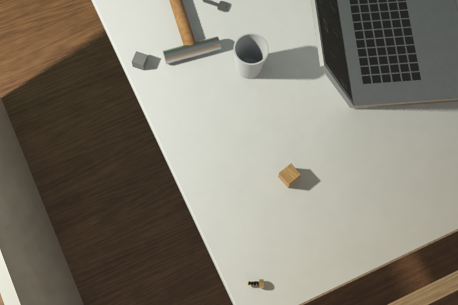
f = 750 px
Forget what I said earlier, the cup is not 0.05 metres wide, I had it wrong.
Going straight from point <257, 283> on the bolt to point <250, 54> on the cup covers 0.43 metres.
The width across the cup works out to 0.06 metres.
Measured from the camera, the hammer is 1.46 metres away.
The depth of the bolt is 1.3 metres.
